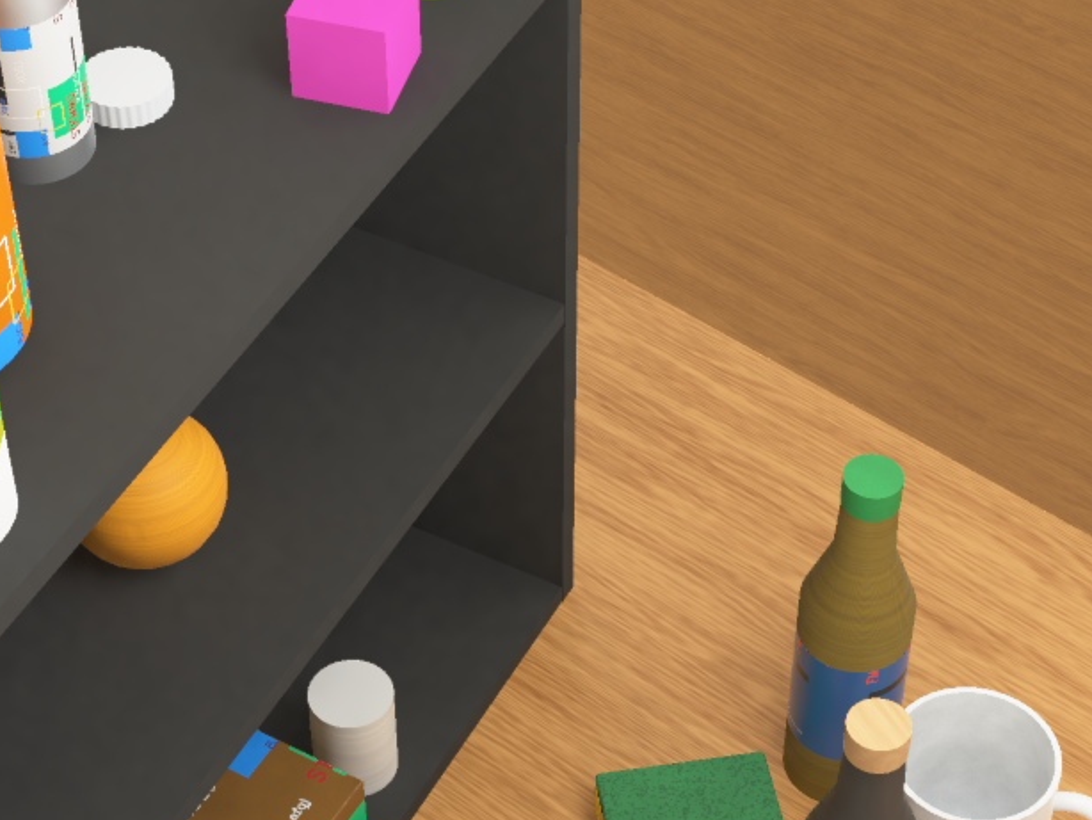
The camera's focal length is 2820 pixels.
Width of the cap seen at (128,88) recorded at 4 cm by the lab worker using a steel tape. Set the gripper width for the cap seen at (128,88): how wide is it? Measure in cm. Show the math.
Actual size ≈ 4.0 cm (given)
No estimate is needed, so the answer is 4.0 cm.
